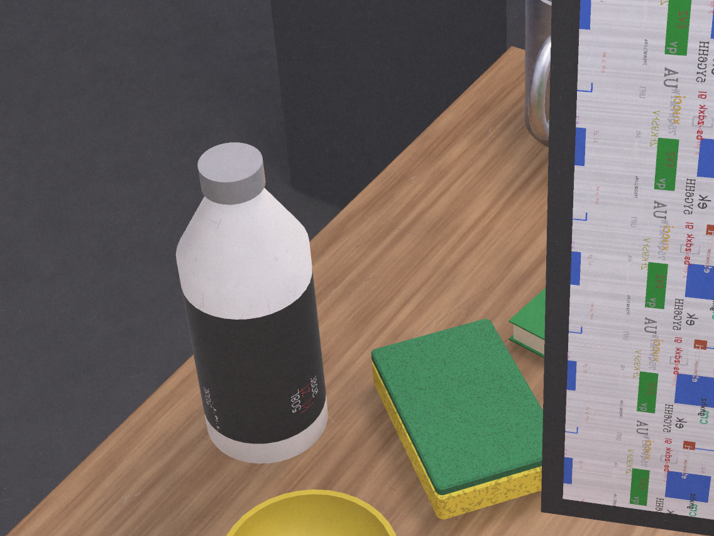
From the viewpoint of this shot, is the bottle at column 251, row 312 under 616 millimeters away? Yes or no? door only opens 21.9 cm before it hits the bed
No
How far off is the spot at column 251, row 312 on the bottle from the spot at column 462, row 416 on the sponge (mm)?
126 millimeters
